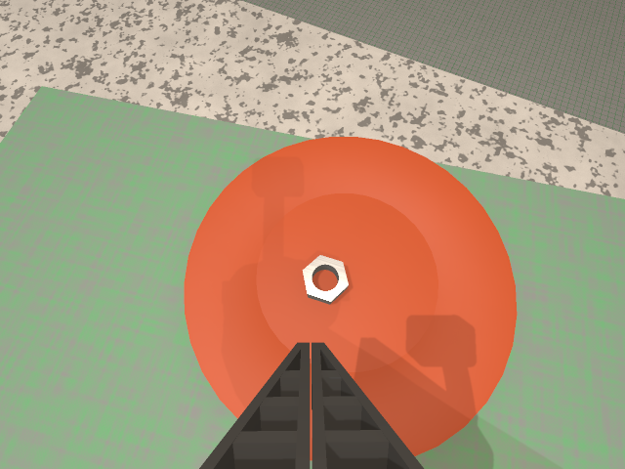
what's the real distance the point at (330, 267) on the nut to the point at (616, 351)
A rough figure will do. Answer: 0.23 m.
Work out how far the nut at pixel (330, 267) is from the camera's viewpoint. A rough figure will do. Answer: 0.24 m.
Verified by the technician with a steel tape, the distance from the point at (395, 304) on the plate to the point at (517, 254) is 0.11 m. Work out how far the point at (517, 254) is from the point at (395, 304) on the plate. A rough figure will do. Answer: 0.11 m.
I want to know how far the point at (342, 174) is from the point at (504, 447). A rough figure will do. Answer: 0.23 m.
